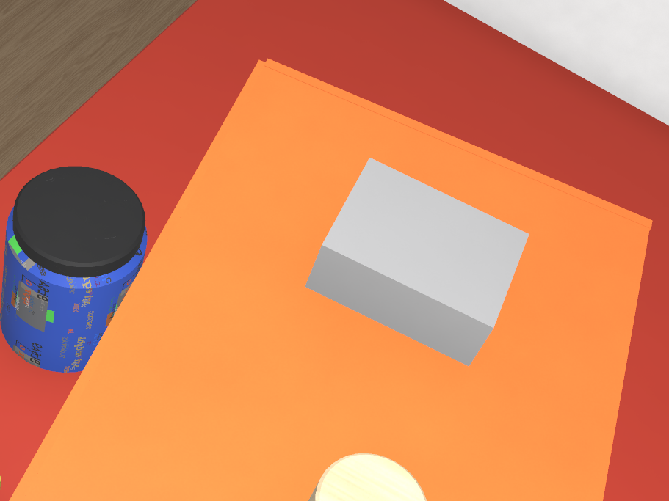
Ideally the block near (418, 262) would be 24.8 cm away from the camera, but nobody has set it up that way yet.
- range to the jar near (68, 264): 73 cm.
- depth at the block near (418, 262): 48.5 cm.
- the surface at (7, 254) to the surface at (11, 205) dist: 15.3 cm.
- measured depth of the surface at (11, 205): 90.2 cm.
